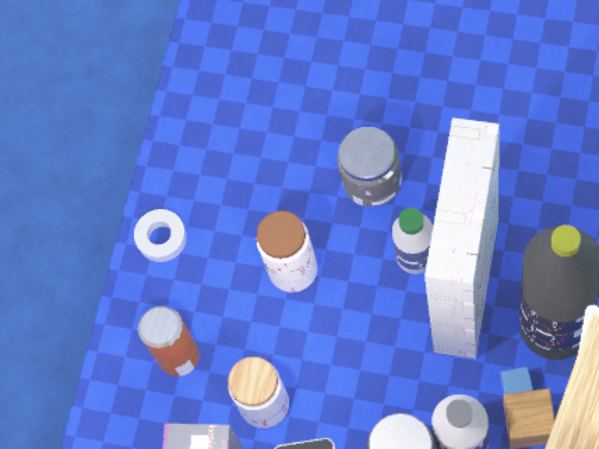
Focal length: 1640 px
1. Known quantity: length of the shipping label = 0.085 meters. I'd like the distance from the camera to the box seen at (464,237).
roughly 1.76 meters
